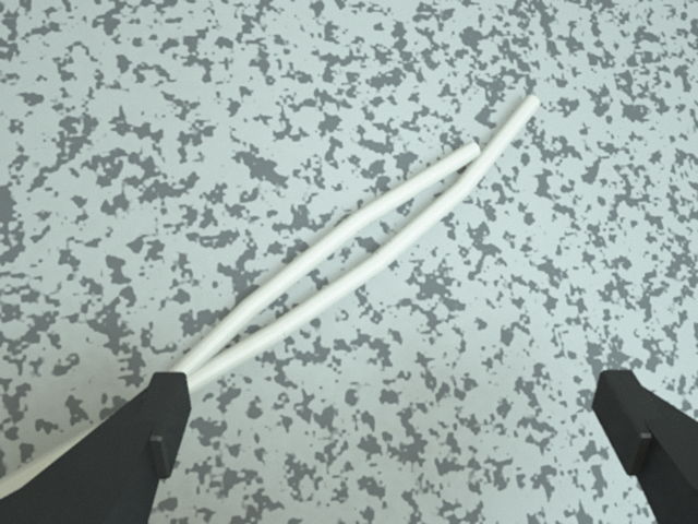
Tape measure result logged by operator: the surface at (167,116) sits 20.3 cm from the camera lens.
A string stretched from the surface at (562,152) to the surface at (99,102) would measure 16.5 cm.
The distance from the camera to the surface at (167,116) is 20.3 cm.
